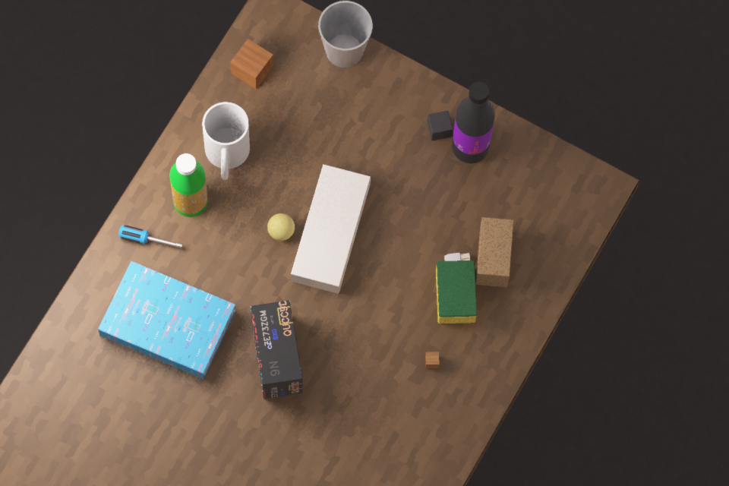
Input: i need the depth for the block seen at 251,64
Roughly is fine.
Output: About 4.3m
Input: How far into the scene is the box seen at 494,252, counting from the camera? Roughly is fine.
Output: About 4.2m
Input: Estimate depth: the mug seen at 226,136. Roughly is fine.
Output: About 4.3m
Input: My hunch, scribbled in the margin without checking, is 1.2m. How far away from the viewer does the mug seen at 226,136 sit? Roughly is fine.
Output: About 4.3m
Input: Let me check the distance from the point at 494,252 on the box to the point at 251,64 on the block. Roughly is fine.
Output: About 0.5m
